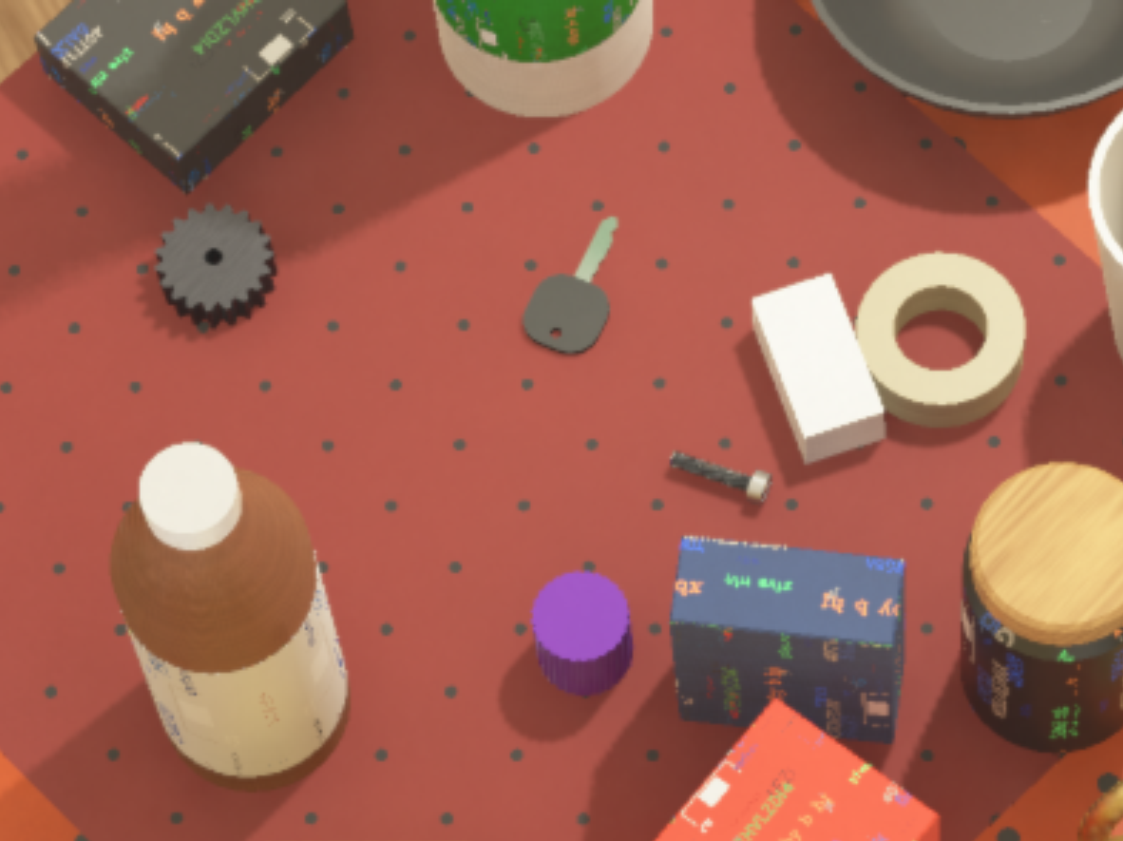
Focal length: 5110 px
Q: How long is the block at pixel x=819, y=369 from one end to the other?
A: approx. 0.06 m
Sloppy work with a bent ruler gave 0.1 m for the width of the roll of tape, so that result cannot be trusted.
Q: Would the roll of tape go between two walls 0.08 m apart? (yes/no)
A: yes
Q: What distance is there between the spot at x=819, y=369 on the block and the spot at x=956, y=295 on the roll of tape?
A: approx. 0.06 m
